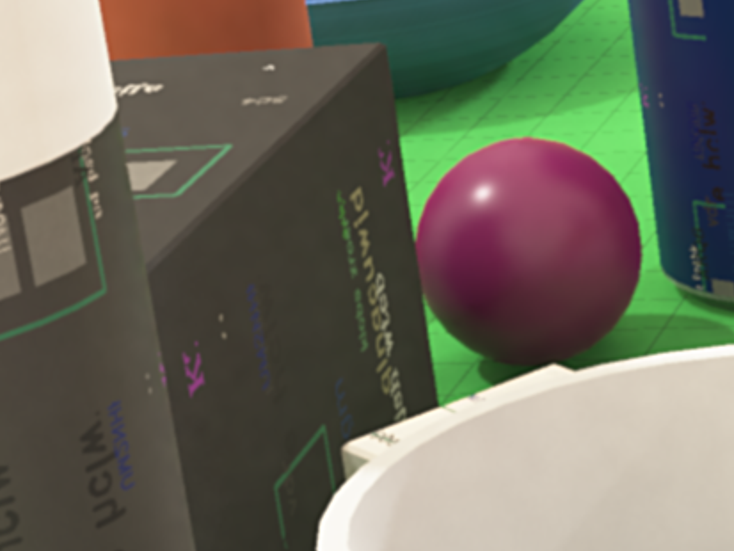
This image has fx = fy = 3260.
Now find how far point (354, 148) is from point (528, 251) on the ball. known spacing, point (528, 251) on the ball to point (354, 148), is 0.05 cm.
0.05 cm can't be right. It looks like about 0.05 m.

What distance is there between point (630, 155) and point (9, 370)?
0.387 m

